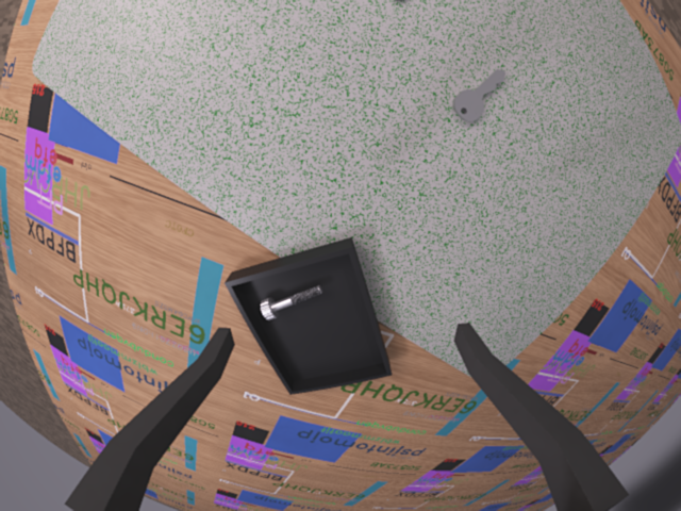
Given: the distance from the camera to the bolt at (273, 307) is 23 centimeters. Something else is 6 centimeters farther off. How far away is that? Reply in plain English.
Going by the figure you gave, it's 29 centimeters.
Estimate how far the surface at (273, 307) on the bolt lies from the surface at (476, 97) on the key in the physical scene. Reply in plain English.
Straight line: 21.7 centimeters.
